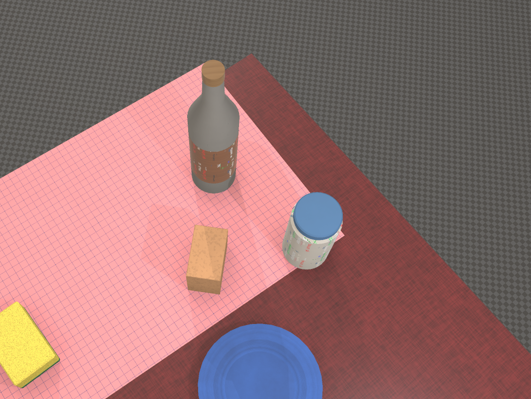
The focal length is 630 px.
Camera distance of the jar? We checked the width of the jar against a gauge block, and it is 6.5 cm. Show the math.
Actual size = 6.5 cm (from the question)
Opposite edges: (289, 219), (334, 241)
Size in the image = √((334 - 289)² + (241 - 219)²) = 50 px
Distance = focal length × actual size / size in the image = 630 × 6.5 / 50 = 81.9 cm
